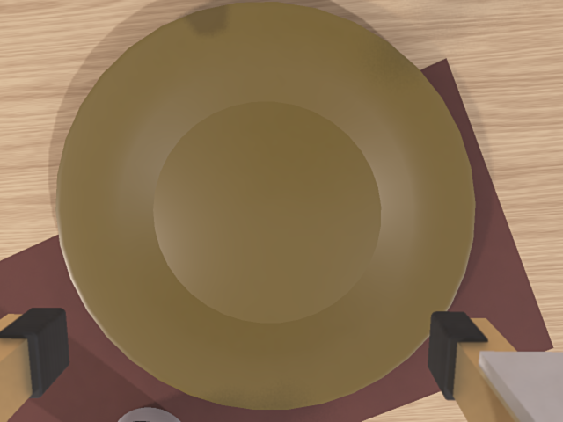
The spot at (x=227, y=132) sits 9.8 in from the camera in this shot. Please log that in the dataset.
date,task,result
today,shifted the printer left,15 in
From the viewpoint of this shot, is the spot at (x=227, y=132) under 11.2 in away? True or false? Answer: True.
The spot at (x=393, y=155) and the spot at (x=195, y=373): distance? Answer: ~6.1 in.
